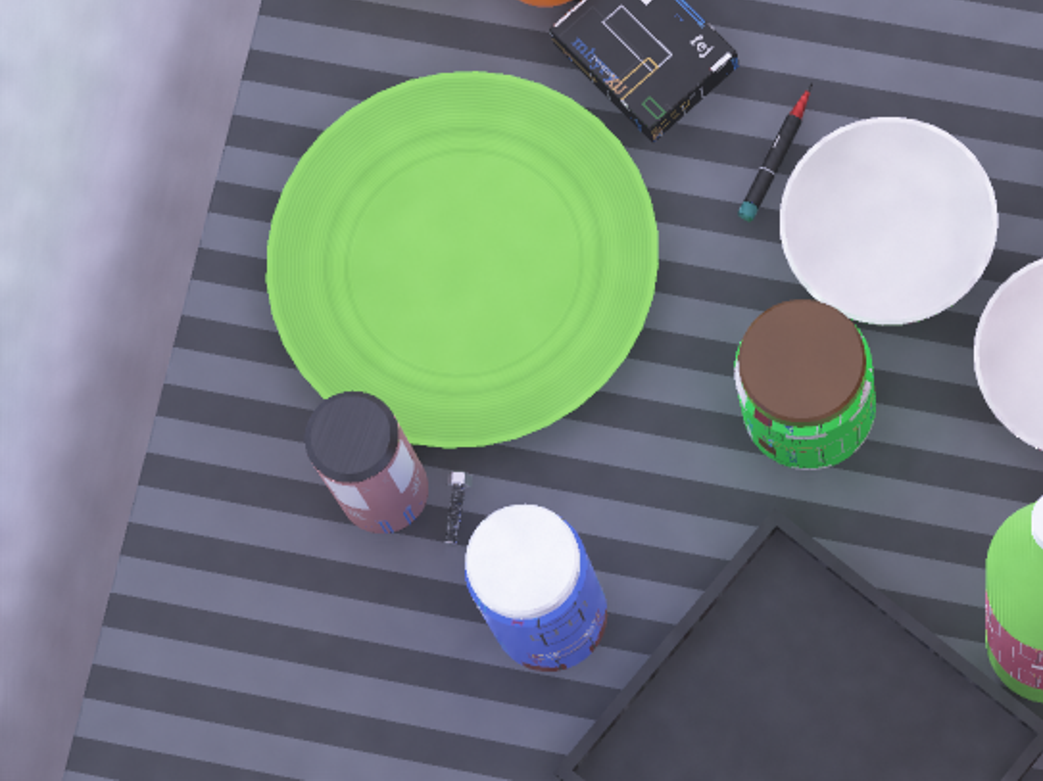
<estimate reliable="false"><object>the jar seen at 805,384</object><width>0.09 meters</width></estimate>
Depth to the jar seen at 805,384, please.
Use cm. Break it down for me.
True size ≈ 7.6 cm
Edges: (740, 397), (872, 371)
Size in the image = √((872 − 740)² + (397 − 371)²) = 135 px
Focal length ≈ 3930 px
Distance from the camera = focal length × true size ÷ size in the image = 3930 × 7.6 ÷ 135 = 221.2 cm
